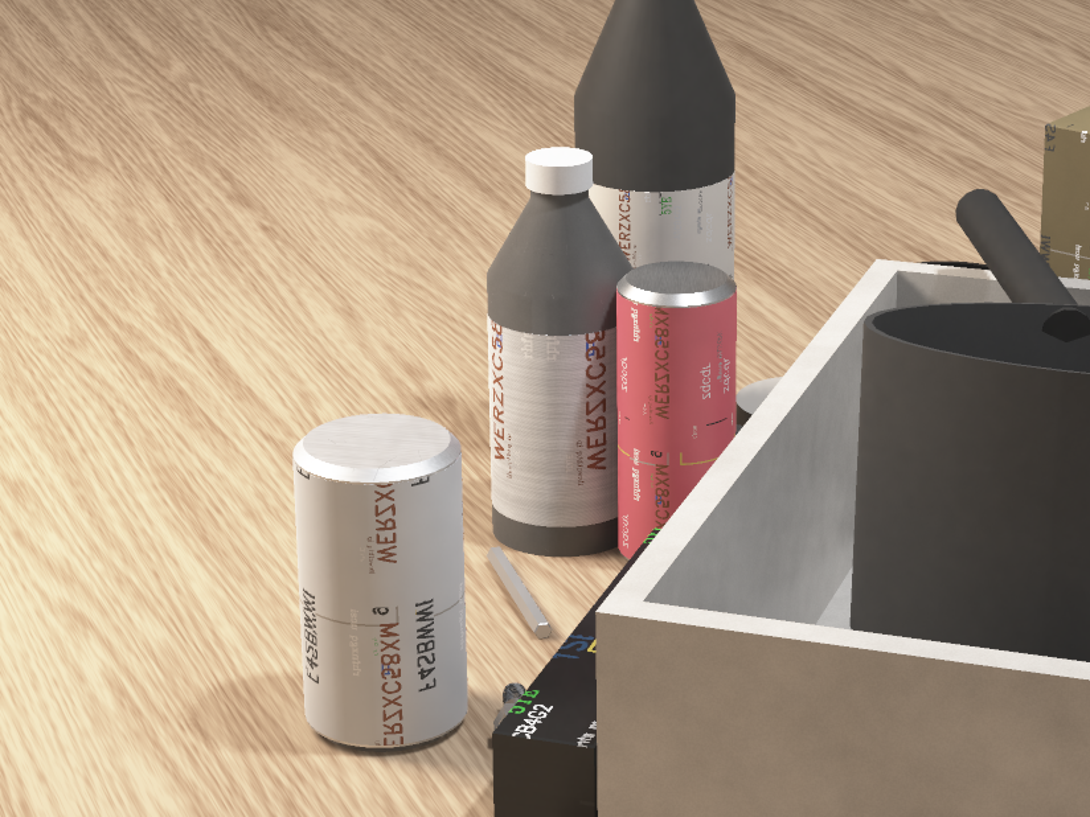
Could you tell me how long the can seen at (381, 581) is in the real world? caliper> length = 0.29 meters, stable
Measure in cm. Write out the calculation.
Real size = 29.0 cm (as stated)
Answer: 29.0 cm
